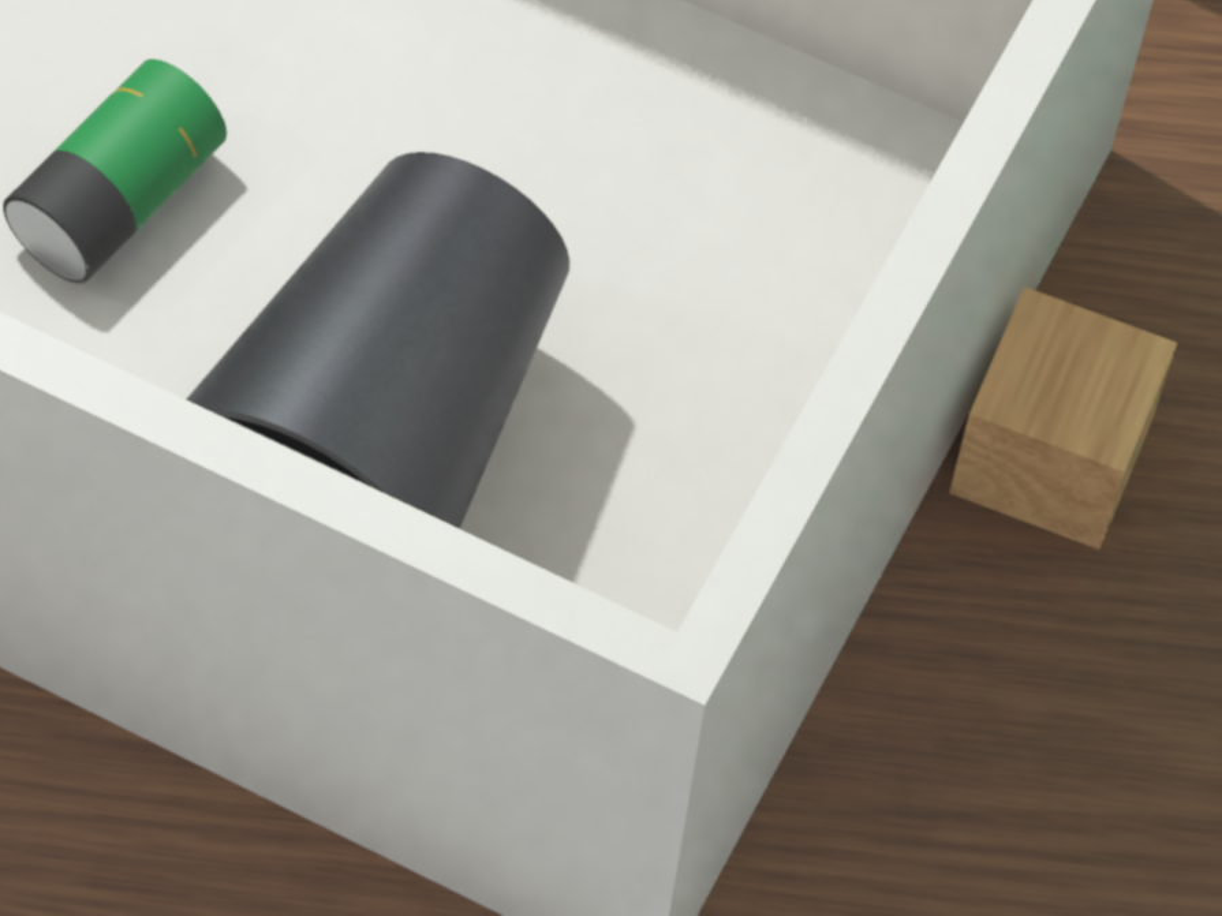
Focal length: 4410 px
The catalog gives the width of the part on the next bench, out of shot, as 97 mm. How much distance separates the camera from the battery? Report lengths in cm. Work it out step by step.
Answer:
True size ≈ 3.2 cm
Opposite edges: (75, 129), (156, 210)
Apparent size = √((156 - 75)² + (210 - 129)²) = 115 px
Depth = focal length × true size / apparent size = 4410 × 3.2 / 115 = 122.7 cm
